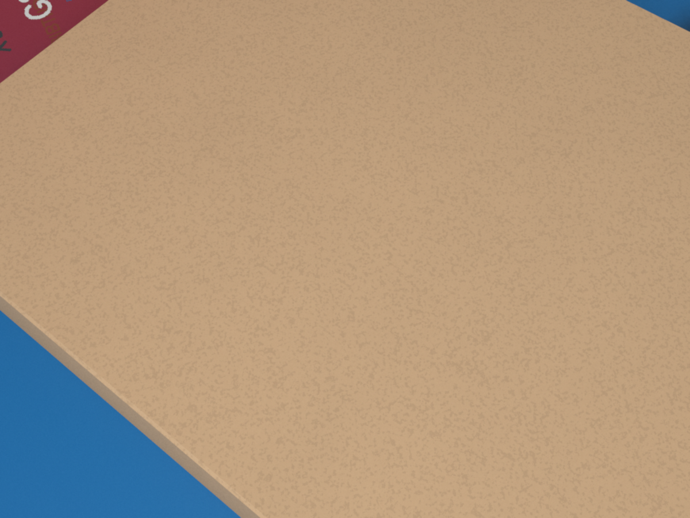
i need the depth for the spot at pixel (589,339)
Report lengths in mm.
164 mm.
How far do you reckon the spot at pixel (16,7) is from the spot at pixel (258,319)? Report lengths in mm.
184 mm.
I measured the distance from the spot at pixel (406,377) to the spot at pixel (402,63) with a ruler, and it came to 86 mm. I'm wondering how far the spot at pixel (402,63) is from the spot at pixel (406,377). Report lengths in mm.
86 mm.
